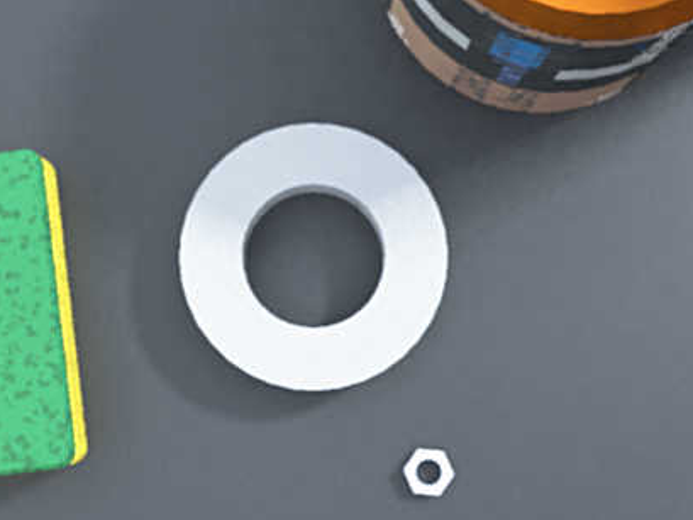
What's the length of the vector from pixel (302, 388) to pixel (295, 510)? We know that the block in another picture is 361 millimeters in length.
around 34 millimeters
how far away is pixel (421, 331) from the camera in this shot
around 436 millimeters
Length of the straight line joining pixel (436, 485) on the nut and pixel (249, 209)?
around 76 millimeters
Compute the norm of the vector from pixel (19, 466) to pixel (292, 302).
around 73 millimeters
